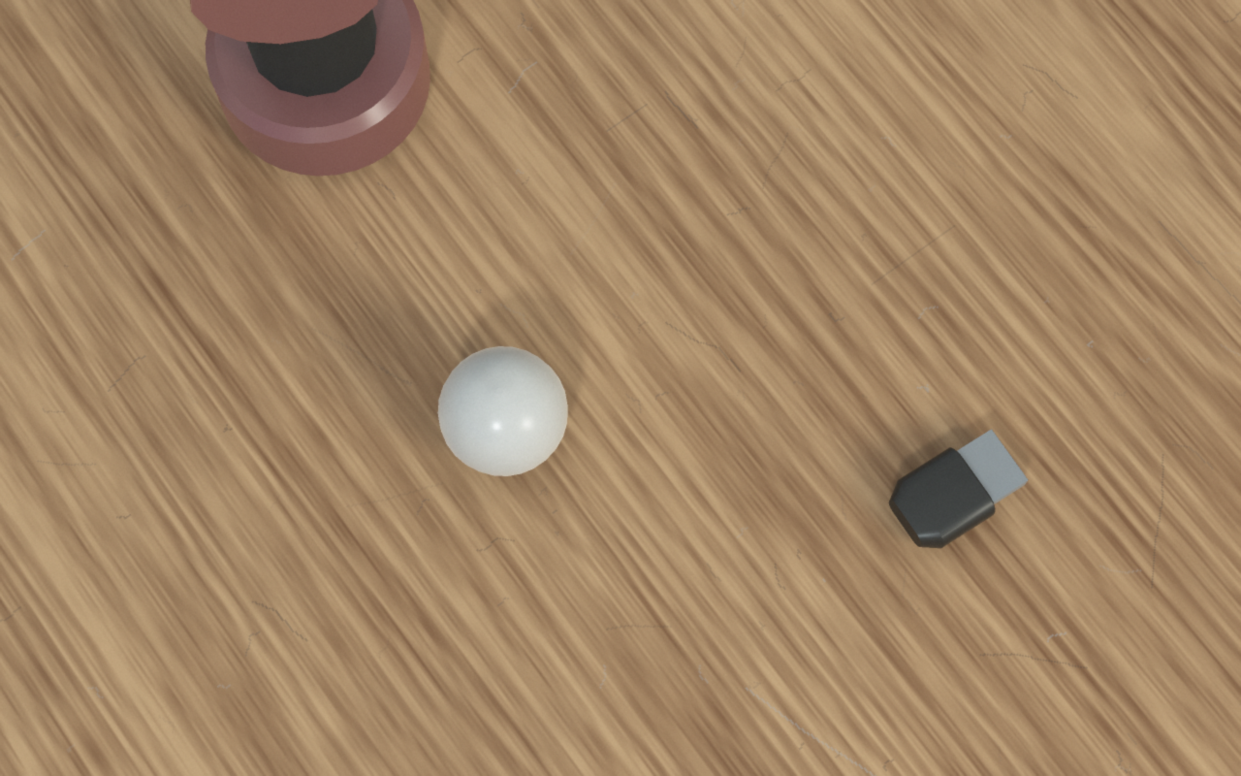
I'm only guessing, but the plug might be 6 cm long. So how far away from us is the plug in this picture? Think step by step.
True size ≈ 4.4 cm
Edge pixels: (901, 525), (1010, 456)
Size in the image = √((1010 - 901)² + (525 - 456)²) = 129 px
Focal length ≈ 2120 px
Depth = focal length × true size / size in the image = 2120 × 4.4 / 129 = 72.3 cm
